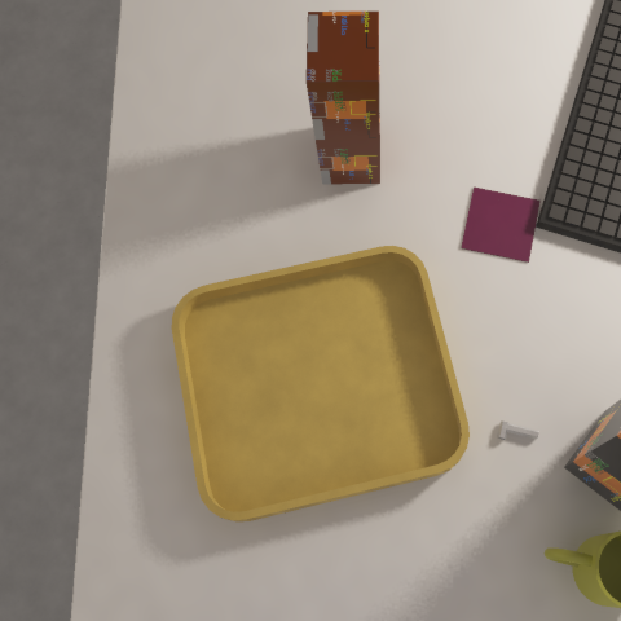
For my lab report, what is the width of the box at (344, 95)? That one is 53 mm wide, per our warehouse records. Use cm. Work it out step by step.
Real span = 5.3 cm, as given
Answer: 5.3 cm
